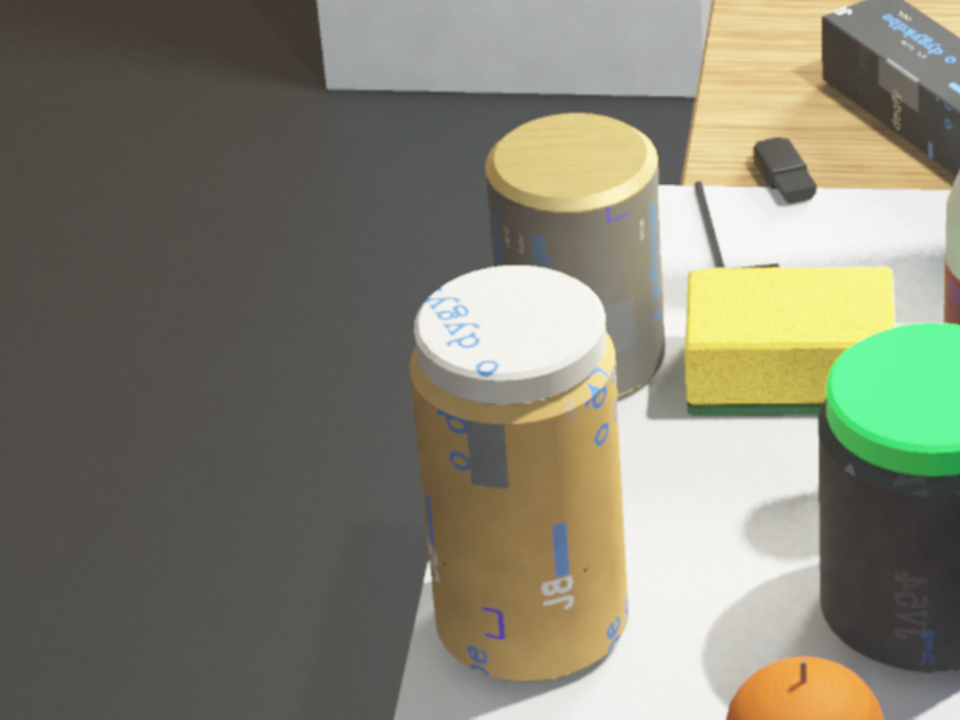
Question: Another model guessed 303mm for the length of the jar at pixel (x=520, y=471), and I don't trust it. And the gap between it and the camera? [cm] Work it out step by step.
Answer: Real span: about 16.5 cm
Opposite edges: (506, 266), (531, 680)
Span in pixels = sqrt((531 - 506)^2 + (680 - 266)^2) = 415 px
Focal length: about 3200 px
Distance = focal length * real span / span in pixels = 3200 * 16.5 / 415 = 127.2 cm
